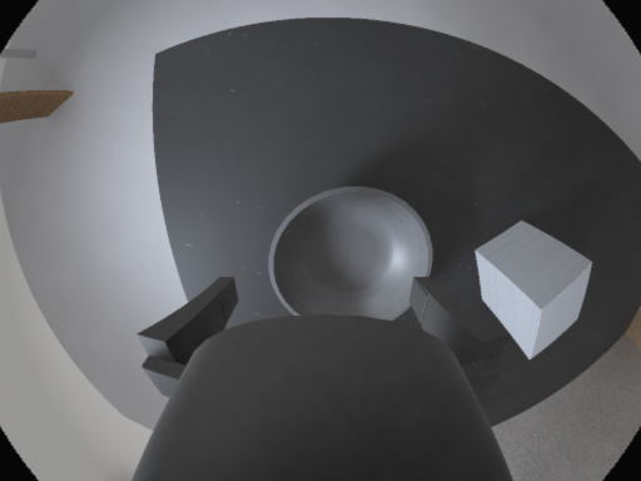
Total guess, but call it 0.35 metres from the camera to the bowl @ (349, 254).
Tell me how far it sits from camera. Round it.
0.16 metres, roughly.

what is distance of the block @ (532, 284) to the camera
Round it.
It's about 0.1 metres away.

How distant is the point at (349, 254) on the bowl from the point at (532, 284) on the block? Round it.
My estimate is 0.13 metres.

